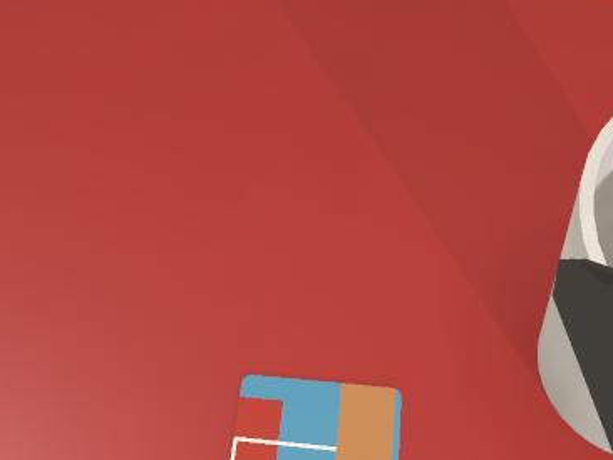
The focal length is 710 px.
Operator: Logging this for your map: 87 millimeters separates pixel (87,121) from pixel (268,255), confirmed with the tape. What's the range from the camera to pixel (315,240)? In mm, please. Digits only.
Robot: 227
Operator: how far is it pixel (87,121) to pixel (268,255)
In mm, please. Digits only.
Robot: 87
